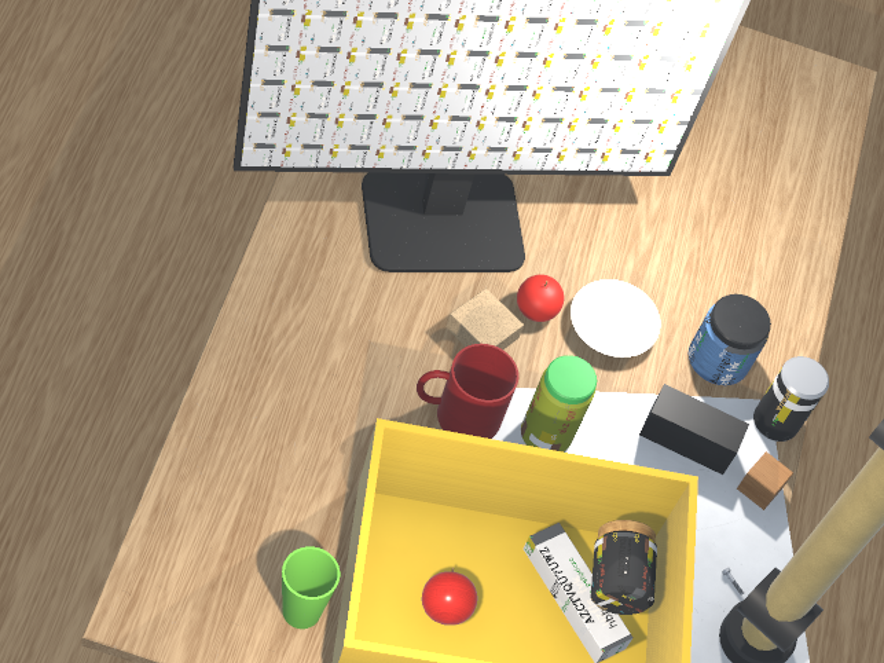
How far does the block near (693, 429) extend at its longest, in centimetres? 13 cm
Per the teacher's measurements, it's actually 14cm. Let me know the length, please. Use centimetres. 14 cm
